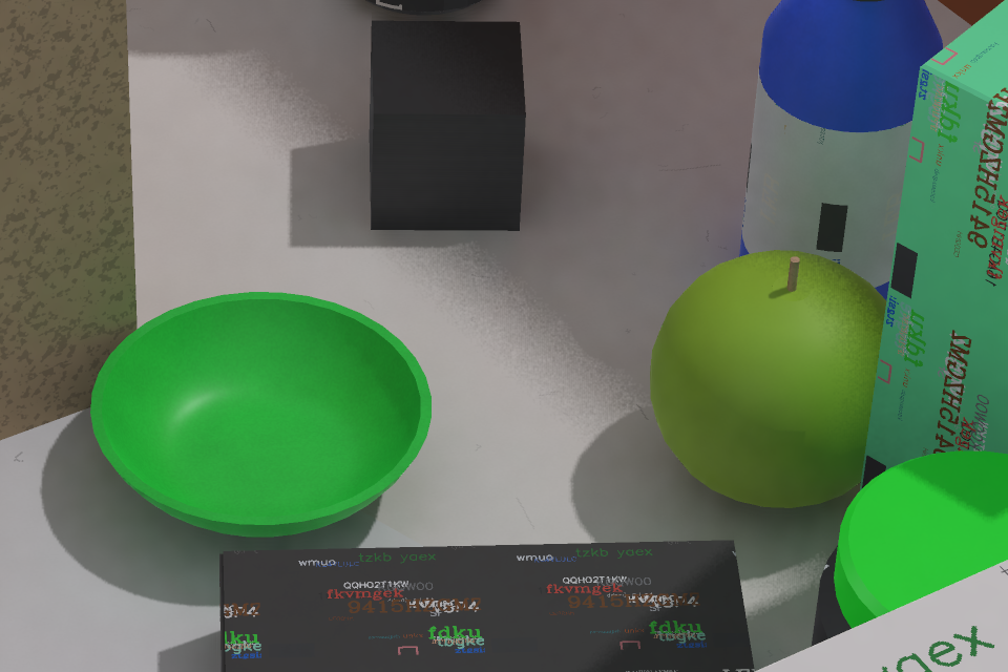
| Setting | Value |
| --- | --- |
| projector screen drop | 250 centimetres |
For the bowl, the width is 9.1 centimetres.
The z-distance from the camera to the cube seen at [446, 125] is 109.7 centimetres.
